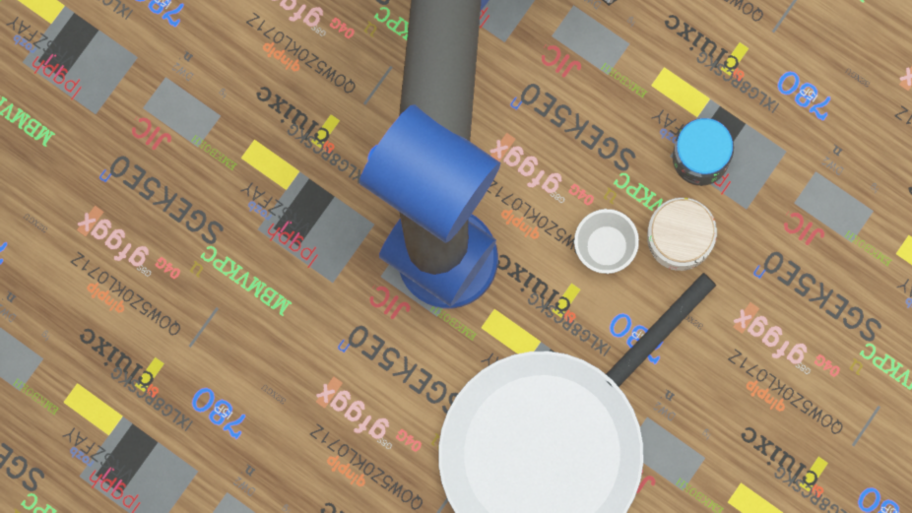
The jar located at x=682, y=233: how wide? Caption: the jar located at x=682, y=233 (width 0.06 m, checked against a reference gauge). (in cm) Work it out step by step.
Actual size = 6.0 cm (from the question)
No estimate is needed, so the answer is 6.0 cm.
